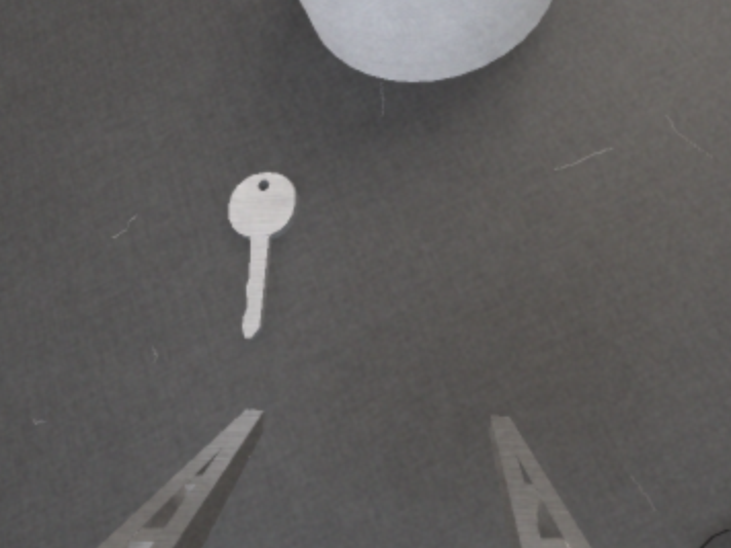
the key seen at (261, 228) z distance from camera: 20 centimeters.
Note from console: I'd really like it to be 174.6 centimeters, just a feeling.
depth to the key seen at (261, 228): 20 centimeters.
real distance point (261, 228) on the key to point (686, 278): 12.6 centimeters.
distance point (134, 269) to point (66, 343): 3 centimeters.
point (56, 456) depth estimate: 19.9 centimeters.
